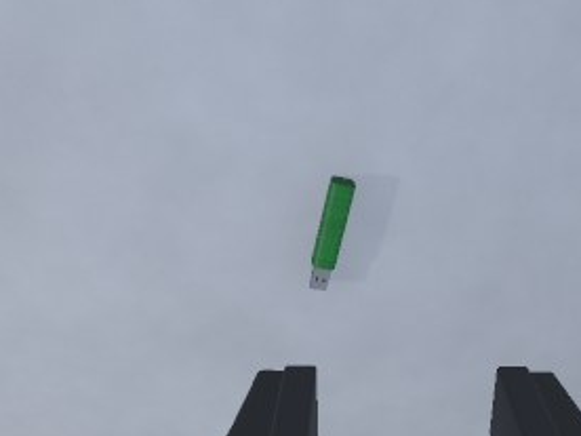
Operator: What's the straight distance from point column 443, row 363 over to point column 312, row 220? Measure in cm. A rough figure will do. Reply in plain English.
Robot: From point column 443, row 363 to point column 312, row 220 it is 11 cm.
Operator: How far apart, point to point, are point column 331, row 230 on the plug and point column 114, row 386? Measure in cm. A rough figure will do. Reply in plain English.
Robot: Measured point to point, point column 331, row 230 on the plug and point column 114, row 386 are 14 cm apart.
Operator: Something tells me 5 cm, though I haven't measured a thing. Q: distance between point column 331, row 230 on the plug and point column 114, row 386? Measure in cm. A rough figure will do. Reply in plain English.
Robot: The distance from point column 331, row 230 on the plug to point column 114, row 386 is 14 cm.
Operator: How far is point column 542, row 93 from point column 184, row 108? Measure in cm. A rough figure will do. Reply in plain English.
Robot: From point column 542, row 93 to point column 184, row 108 it is 15 cm.
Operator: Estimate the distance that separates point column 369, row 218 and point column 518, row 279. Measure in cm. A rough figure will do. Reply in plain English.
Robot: Point column 369, row 218 and point column 518, row 279 are 8 cm apart.
